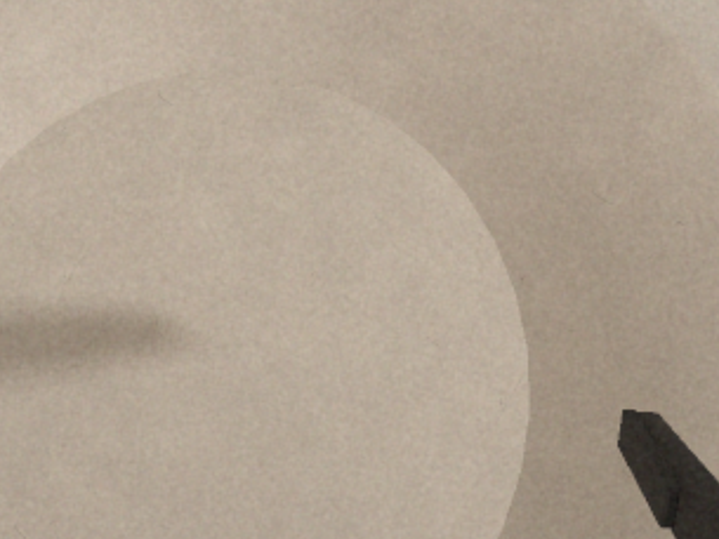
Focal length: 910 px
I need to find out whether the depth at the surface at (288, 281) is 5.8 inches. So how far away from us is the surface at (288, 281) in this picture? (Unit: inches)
Depth: 7.4 inches.

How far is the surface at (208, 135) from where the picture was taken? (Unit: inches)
Estimated at 7.6 inches.

